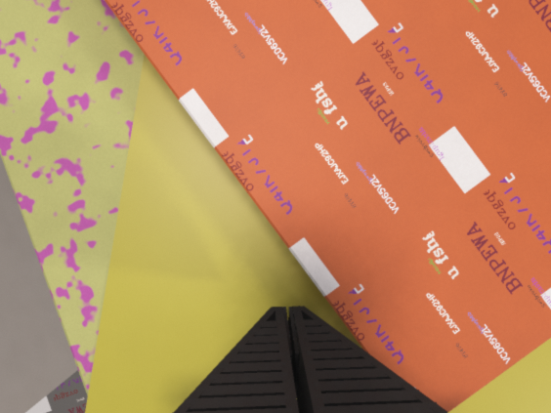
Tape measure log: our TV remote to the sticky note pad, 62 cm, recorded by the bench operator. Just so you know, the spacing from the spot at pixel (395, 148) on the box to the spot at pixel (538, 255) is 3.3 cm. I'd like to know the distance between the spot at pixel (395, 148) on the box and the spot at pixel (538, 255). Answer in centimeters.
3.3 cm

